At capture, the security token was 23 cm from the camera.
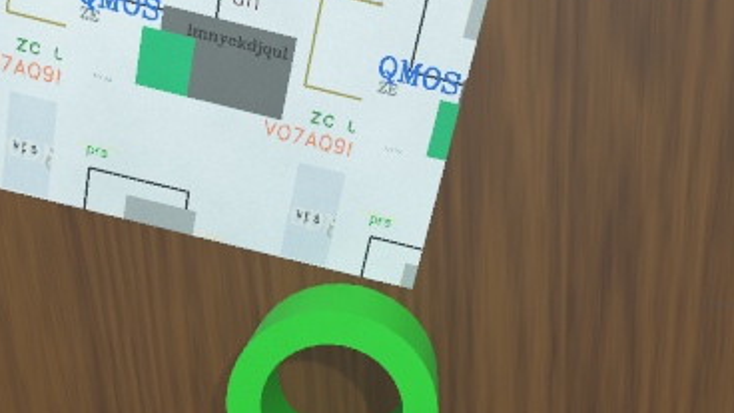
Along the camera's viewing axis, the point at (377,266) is 17.3 cm out.
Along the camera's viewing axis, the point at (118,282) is 18 cm out.
